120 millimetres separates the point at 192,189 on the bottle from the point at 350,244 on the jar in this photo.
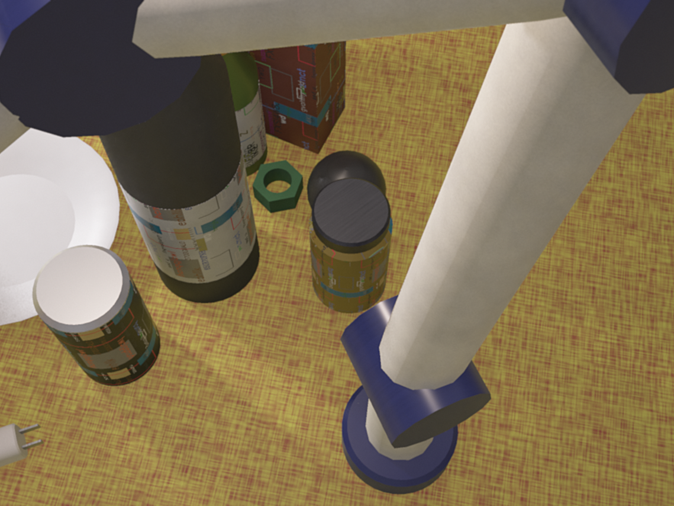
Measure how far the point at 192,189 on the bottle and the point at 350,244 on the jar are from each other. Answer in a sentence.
The direct distance between the point at 192,189 on the bottle and the point at 350,244 on the jar works out to 120 millimetres.
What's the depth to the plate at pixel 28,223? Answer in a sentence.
Measured from the camera, the plate at pixel 28,223 is 745 millimetres away.
